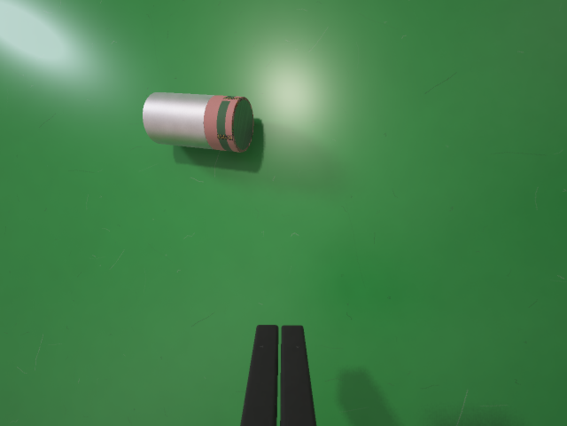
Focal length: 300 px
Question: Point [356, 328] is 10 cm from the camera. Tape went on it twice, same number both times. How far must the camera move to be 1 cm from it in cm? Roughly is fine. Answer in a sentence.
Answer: That would be 9 cm.

